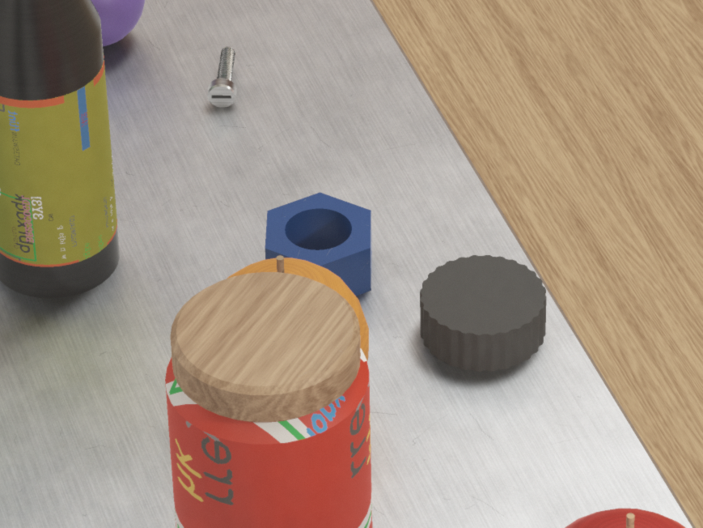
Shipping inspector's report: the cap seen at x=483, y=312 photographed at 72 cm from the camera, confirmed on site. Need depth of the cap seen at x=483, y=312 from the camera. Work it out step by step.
Distance from the camera = 72.0 cm (given)
There's nothing to calculate: the depth is 72.0 cm.
